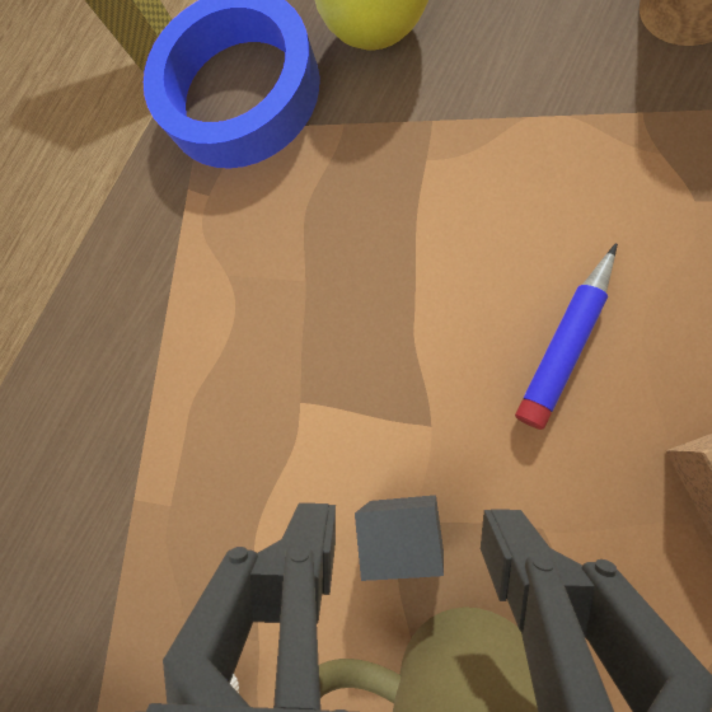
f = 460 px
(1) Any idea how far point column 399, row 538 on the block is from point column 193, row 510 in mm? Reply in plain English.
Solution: Measured point to point, point column 399, row 538 on the block and point column 193, row 510 are 121 mm apart.
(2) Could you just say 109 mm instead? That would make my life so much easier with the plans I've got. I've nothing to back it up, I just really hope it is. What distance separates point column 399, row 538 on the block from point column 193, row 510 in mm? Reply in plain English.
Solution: The distance from point column 399, row 538 on the block to point column 193, row 510 is 121 mm.
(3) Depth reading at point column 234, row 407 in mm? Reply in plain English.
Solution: The camera is separated from point column 234, row 407 by 249 mm.
